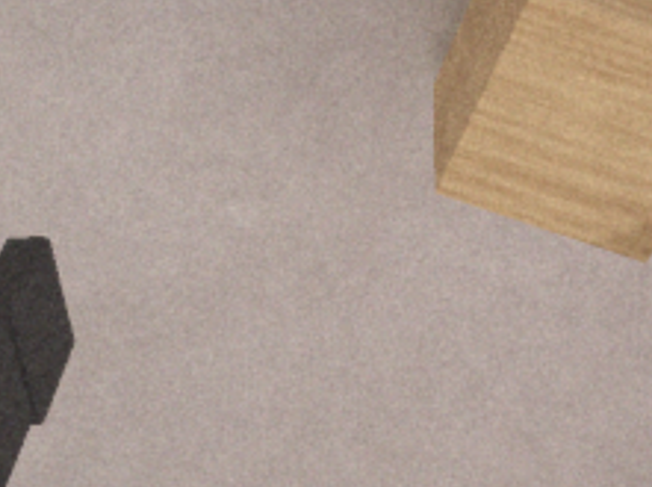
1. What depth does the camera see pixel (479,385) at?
Measured from the camera, pixel (479,385) is 23.1 centimetres away.
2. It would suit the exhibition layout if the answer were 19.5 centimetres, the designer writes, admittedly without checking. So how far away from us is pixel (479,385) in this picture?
In camera coordinates, pixel (479,385) has a depth of 23.1 centimetres.
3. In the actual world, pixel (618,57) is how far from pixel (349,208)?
Measured point to point, pixel (618,57) and pixel (349,208) are 7.8 centimetres apart.
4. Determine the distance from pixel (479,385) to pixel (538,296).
The Euclidean distance from pixel (479,385) to pixel (538,296) measures 2.9 centimetres.
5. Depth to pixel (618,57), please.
Relative to the camera, pixel (618,57) sits at a depth of 13.9 centimetres.
